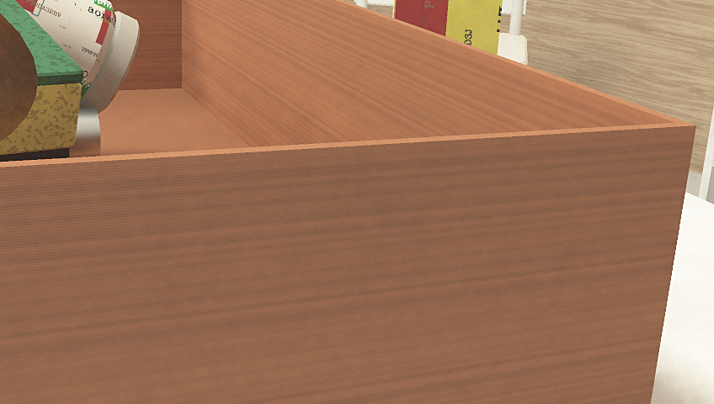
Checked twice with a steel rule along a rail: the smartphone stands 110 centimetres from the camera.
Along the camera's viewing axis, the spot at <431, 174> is 26.3 centimetres out.
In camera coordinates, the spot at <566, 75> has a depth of 344.1 centimetres.
